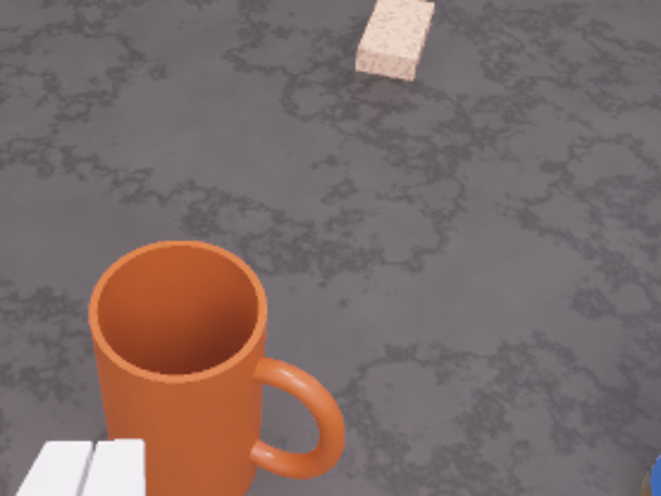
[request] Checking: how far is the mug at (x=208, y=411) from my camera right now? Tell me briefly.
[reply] About 32 centimeters.
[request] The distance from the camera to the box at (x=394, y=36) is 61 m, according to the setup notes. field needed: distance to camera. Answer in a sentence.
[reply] It looks closer to 60.8 centimeters, so I'd double-check that 61 m.
